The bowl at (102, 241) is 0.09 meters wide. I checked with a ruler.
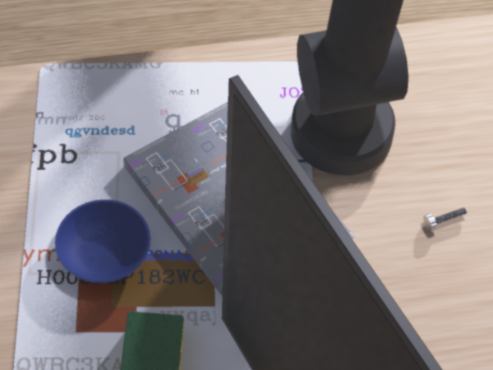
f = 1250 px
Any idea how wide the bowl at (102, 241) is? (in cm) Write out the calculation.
Physical size = 9.0 cm (your figure)
No estimate is needed, so the answer is 9.0 cm.
